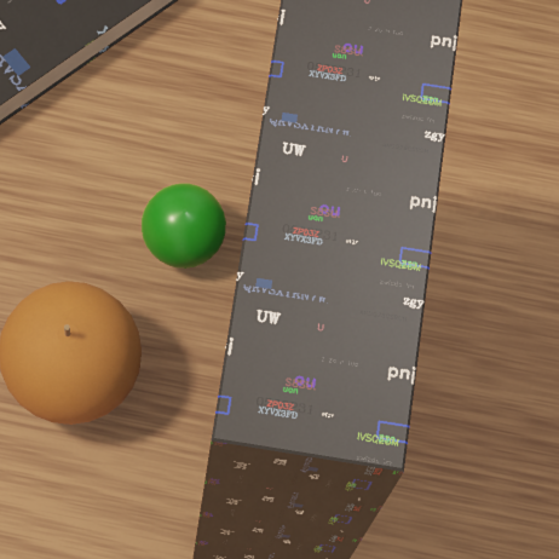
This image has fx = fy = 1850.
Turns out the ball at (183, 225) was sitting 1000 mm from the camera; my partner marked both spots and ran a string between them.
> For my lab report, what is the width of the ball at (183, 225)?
~46 mm
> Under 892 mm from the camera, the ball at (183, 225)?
no
